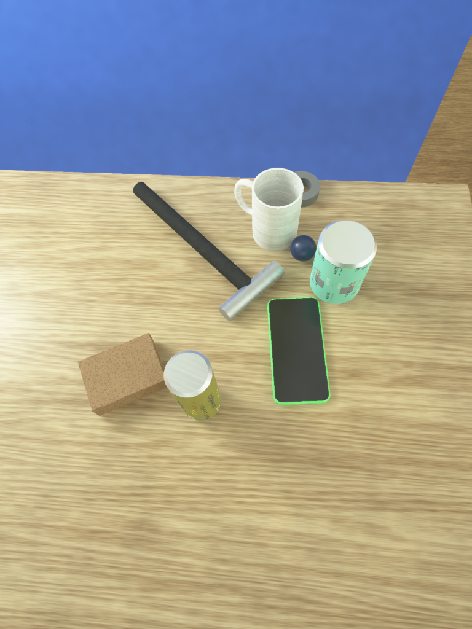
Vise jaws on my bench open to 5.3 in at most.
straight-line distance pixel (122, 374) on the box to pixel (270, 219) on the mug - 11.5 in
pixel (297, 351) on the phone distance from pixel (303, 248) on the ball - 6 in
